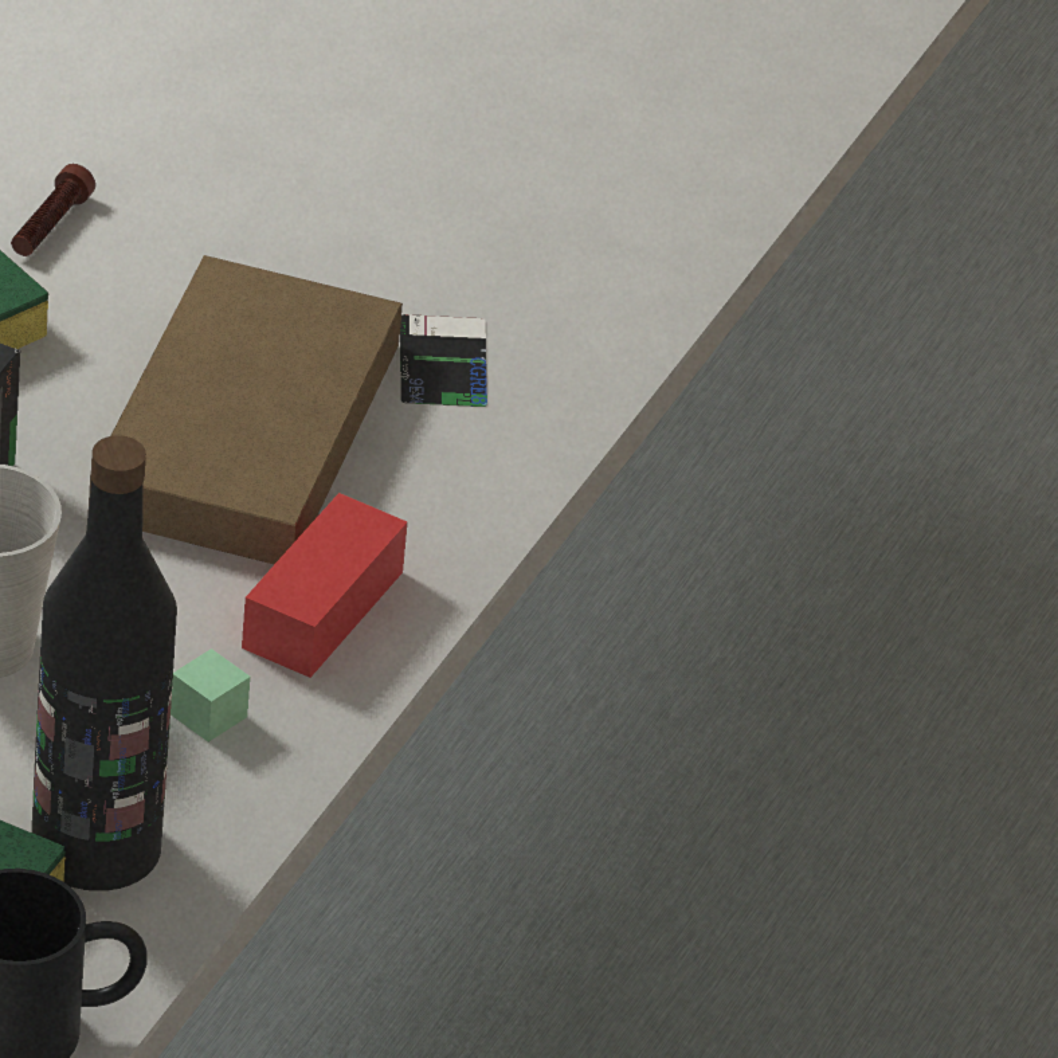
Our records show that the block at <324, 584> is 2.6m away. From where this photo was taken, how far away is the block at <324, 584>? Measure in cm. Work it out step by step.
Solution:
Distance ≈ 260.0 cm (as stated)
There's nothing to calculate: the depth is 260.0 cm.
